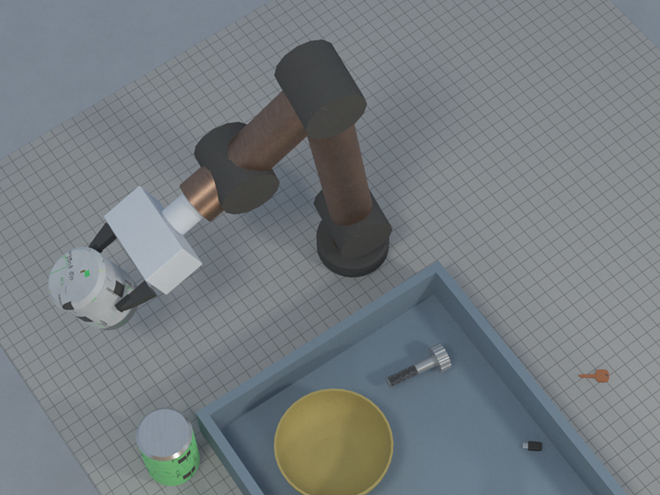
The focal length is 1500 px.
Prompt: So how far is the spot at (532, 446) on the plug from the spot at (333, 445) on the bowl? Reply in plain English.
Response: Around 0.27 m.

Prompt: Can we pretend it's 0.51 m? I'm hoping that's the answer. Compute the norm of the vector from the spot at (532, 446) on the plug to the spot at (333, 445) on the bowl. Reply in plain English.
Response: About 0.27 m, straight-line.

